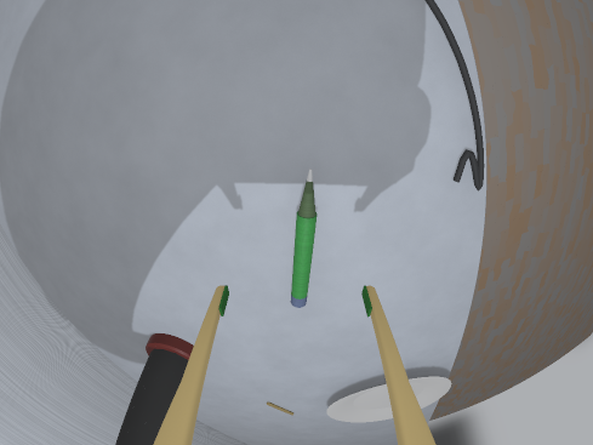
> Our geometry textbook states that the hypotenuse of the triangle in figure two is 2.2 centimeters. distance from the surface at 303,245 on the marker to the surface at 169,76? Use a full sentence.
In the real scene, the surface at 303,245 on the marker and the surface at 169,76 are separated by 15.7 centimeters, point to point.
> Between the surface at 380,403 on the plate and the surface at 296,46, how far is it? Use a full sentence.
A string stretched from the surface at 380,403 on the plate to the surface at 296,46 would measure 55.2 centimeters.
